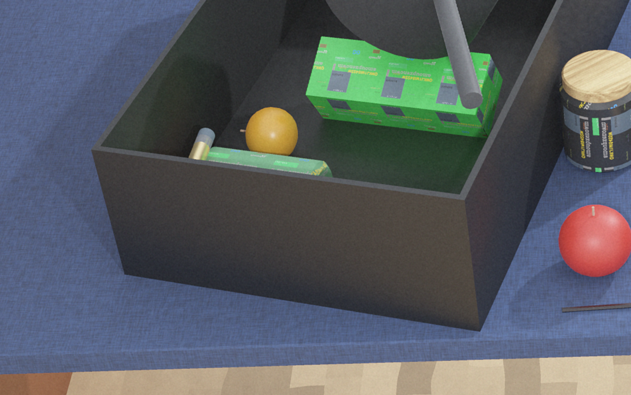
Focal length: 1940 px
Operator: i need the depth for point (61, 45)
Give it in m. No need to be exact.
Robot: 2.4 m
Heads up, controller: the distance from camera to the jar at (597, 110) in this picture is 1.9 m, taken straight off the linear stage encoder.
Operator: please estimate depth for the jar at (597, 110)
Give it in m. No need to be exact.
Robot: 1.9 m
